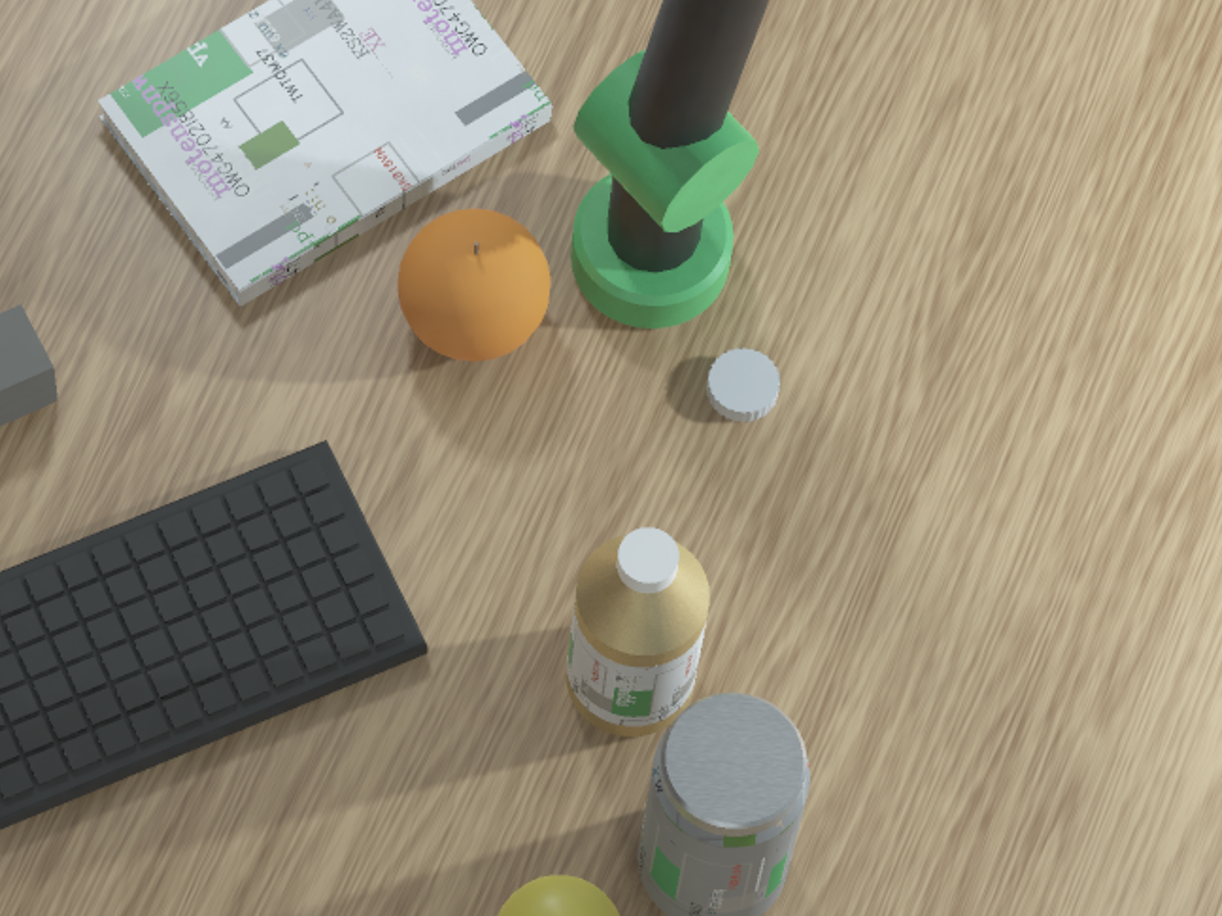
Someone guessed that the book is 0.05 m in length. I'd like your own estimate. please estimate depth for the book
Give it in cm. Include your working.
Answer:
True size ≈ 20.8 cm
Edges: (167, 204), (483, 15)
Size in pixels = √((483 - 167)² + (204 - 15)²) = 368 px
Focal length ≈ 4800 px
Depth = focal length · true size / size in pixels = 4800 · 20.8 / 368 = 271.3 cm
